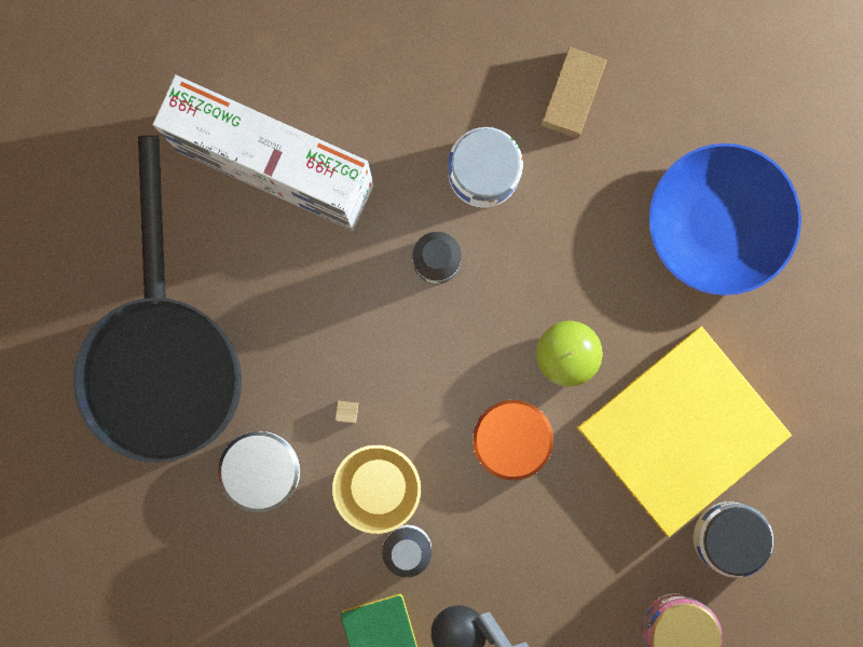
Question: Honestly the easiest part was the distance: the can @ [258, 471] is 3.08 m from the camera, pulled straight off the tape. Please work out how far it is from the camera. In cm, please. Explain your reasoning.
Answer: Depth = 308.0 cm (from the question)
No estimate is needed, so the answer is 308.0 cm.
